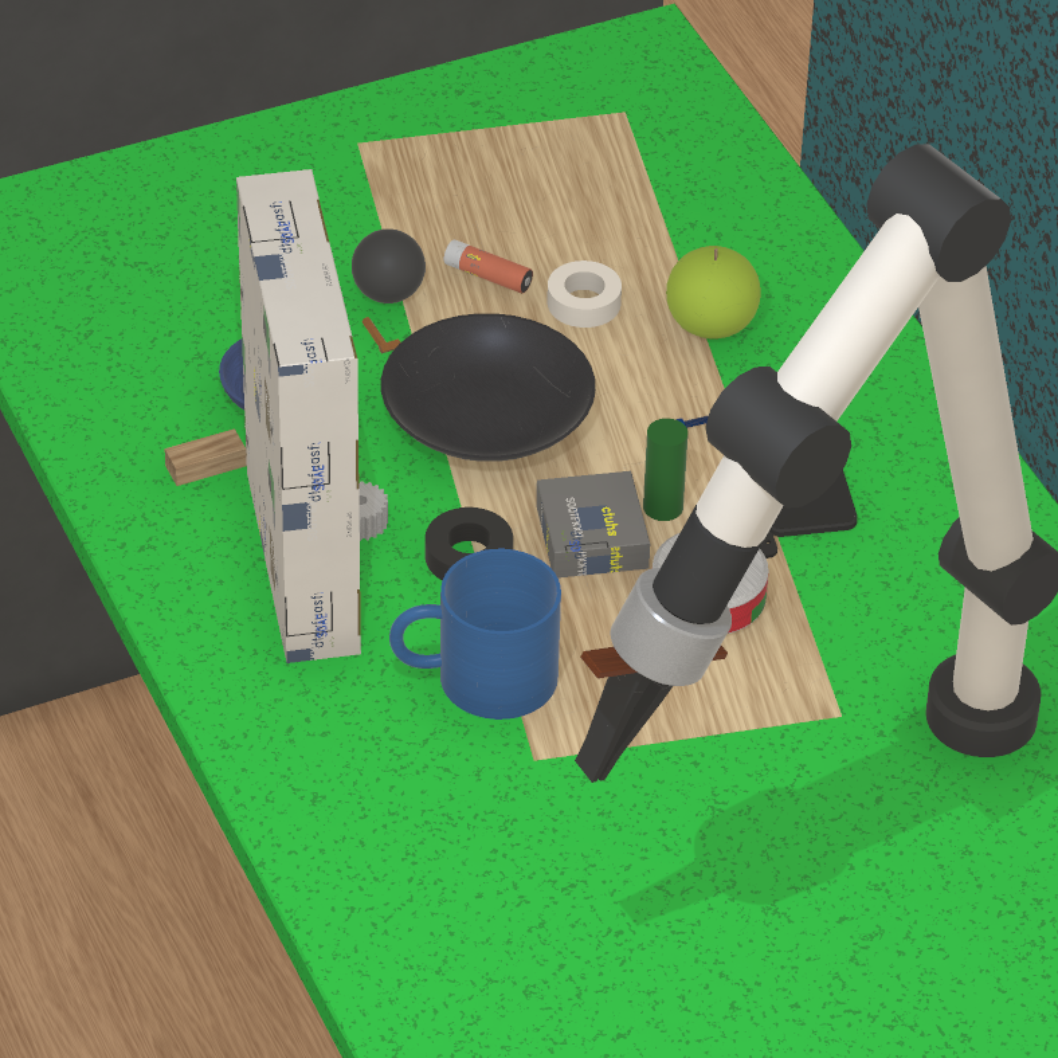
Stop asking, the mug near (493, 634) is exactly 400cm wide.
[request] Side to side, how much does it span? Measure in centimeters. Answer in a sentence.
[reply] I think there's been a mix-up: it looks like 11cm, not 400cm.
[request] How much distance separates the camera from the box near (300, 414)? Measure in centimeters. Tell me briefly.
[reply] Approximately 289cm.
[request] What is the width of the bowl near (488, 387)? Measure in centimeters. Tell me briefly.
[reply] Around 16cm, I'd say.
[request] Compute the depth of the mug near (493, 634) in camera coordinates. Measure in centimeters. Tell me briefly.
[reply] Roughly 296cm.
